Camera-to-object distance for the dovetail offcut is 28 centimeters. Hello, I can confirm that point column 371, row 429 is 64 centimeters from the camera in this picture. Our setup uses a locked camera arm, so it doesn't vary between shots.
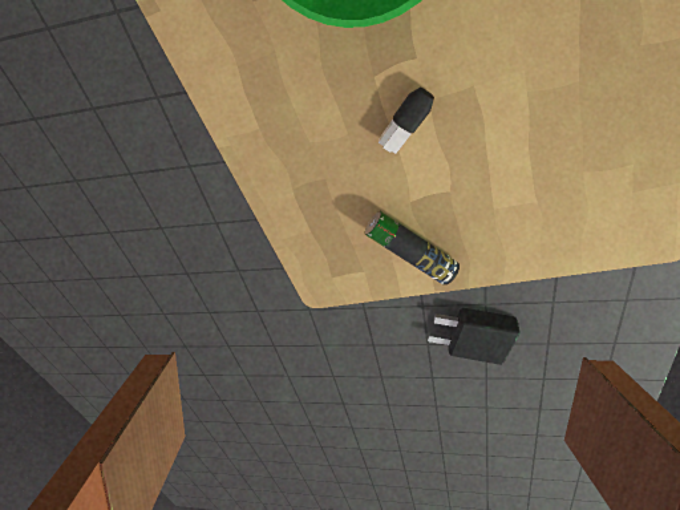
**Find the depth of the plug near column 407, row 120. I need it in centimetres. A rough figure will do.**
roughly 32 centimeters

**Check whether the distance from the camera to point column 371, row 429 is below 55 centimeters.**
nope

